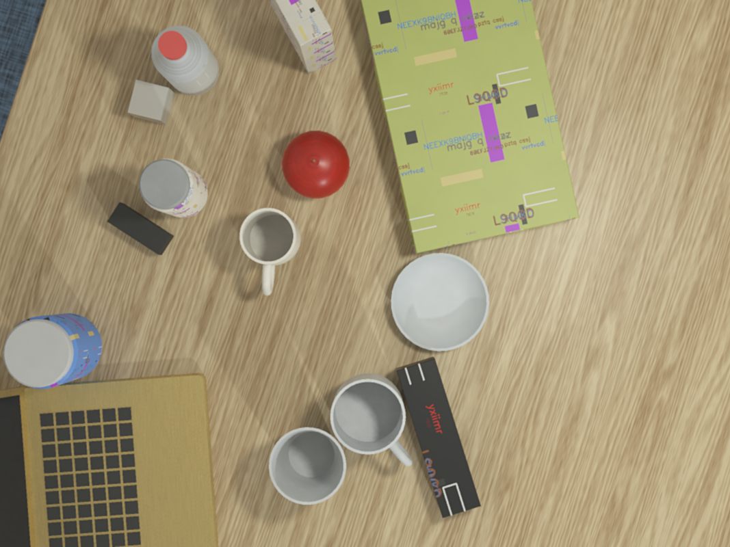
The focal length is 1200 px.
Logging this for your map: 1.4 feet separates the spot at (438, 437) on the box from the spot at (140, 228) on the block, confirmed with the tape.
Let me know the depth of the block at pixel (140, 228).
4.7 feet
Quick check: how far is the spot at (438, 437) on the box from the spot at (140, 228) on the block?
1.4 feet
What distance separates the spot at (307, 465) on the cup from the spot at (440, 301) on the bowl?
0.8 feet
